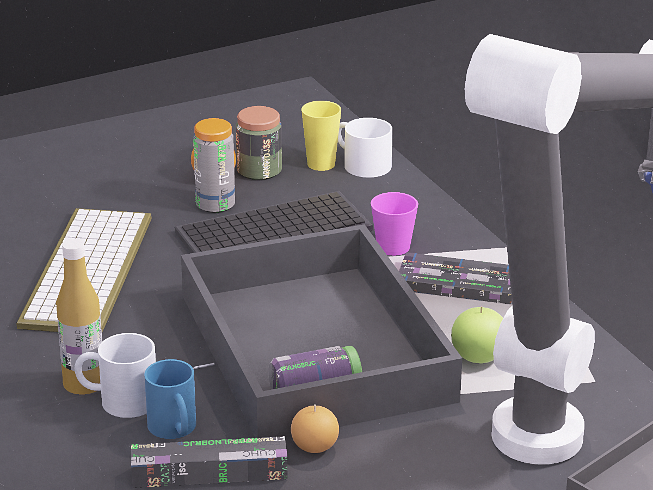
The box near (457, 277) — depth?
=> 9 feet
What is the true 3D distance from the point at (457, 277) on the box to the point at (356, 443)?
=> 1.4 feet
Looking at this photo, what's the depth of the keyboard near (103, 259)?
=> 9.2 feet
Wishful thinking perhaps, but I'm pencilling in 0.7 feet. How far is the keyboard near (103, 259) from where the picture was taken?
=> 9.2 feet
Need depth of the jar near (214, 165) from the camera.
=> 9.6 feet
